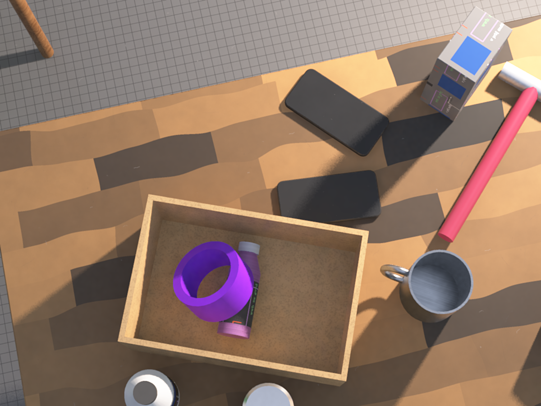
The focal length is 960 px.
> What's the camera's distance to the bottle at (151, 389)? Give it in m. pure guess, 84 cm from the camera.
1.22m
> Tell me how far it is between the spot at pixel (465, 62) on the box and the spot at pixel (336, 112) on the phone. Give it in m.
0.22m
